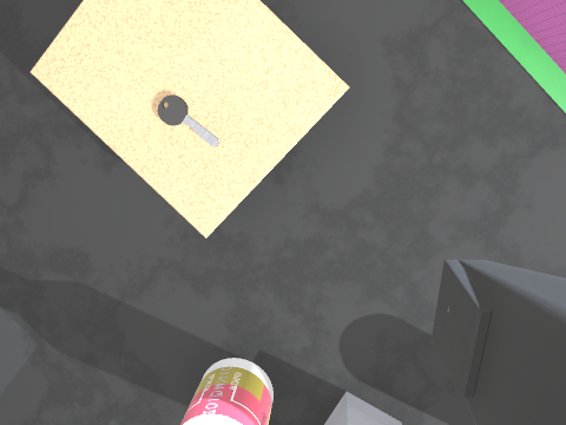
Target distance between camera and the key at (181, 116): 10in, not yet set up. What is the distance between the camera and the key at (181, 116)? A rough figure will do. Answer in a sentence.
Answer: The key at (181, 116) is at a depth of 13in.
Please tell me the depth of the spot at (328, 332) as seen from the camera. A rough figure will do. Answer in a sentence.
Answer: The depth of the spot at (328, 332) is 17in.
